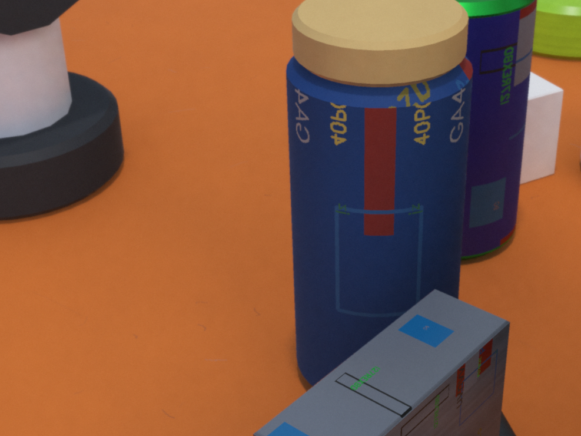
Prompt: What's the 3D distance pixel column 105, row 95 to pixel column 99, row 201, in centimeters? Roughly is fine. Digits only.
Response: 6

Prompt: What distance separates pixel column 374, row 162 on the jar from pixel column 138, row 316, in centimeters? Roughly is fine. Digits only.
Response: 16

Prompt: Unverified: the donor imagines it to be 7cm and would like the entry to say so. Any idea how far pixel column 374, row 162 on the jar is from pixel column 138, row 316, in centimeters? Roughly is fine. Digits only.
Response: 16

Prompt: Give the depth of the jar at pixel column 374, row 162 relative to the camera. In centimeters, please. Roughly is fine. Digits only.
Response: 34

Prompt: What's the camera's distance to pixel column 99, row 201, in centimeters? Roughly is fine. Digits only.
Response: 53

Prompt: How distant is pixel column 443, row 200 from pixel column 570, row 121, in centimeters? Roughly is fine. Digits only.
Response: 27

